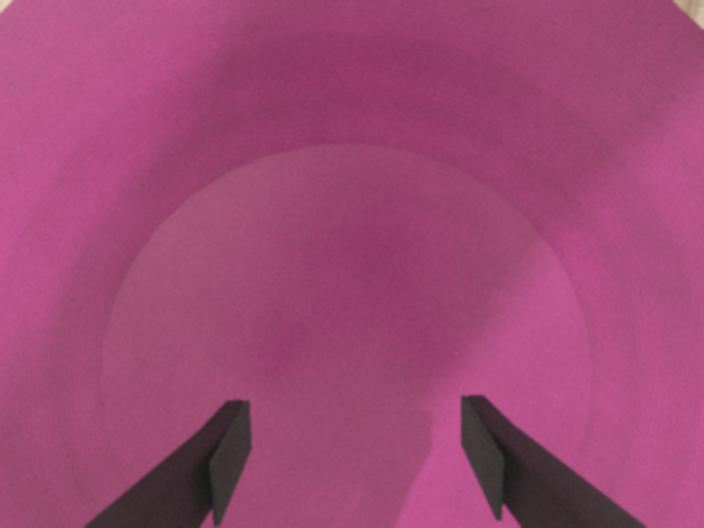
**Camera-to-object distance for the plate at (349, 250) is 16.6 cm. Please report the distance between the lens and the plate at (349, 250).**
16.6 cm

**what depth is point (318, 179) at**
Approximately 16.2 cm

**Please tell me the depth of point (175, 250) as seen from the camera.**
Approximately 16.6 cm

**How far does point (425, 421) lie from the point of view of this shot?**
Approximately 17.5 cm

